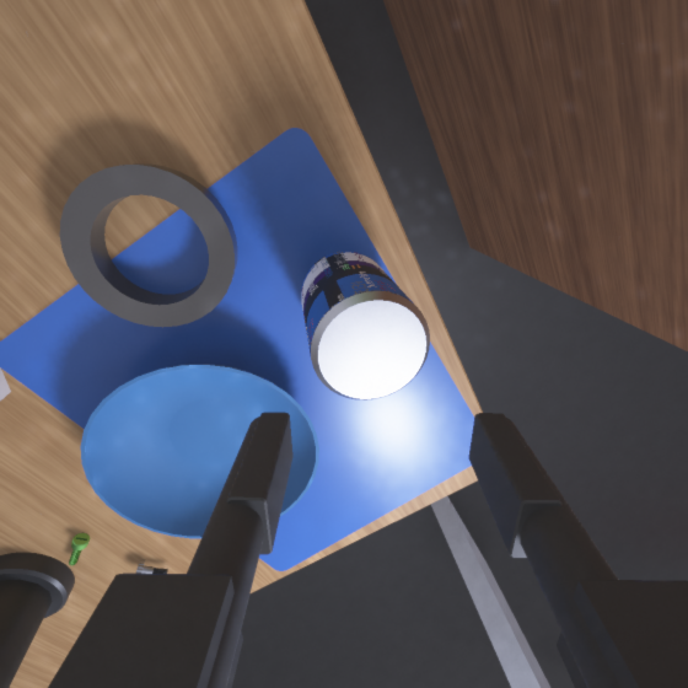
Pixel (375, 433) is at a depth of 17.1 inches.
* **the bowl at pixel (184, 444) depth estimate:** 15.5 inches.
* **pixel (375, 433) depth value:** 17.1 inches.
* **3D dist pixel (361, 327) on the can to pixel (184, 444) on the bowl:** 10.4 inches.
